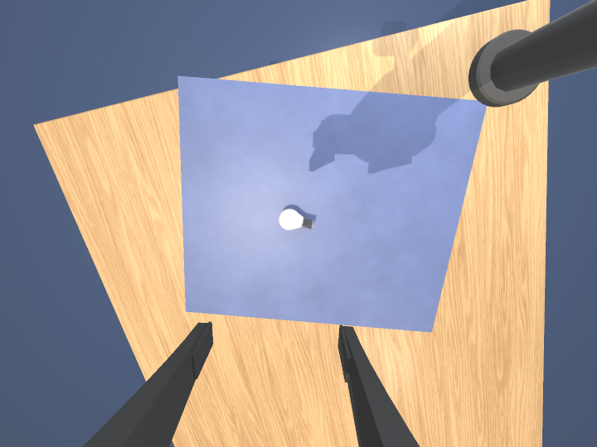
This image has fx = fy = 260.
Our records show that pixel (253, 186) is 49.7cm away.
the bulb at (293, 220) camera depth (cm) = 47.3
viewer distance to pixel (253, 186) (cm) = 49.7
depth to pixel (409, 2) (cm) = 103.8
